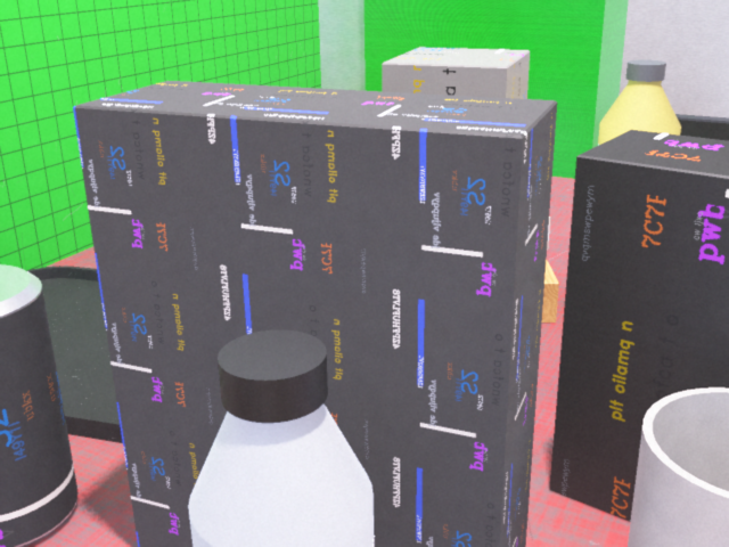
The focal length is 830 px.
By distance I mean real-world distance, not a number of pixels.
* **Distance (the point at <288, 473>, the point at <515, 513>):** 141 mm
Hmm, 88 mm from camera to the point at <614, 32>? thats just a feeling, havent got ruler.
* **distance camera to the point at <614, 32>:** 2446 mm
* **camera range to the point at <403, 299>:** 281 mm
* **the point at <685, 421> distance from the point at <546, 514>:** 111 mm
